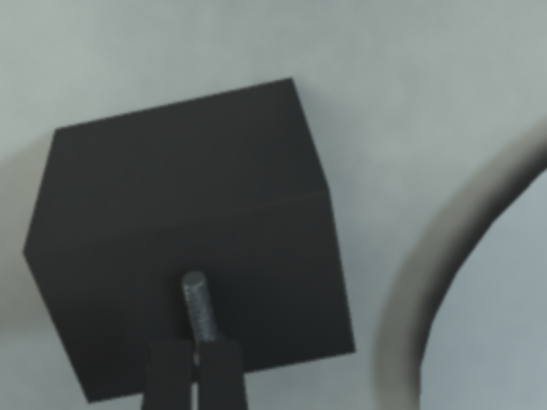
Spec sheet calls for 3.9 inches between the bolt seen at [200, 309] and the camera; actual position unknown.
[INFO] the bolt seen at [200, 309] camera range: 6.2 inches
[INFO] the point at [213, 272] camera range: 6.3 inches
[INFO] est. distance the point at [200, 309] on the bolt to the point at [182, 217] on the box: 0.8 inches
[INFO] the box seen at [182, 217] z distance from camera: 6 inches
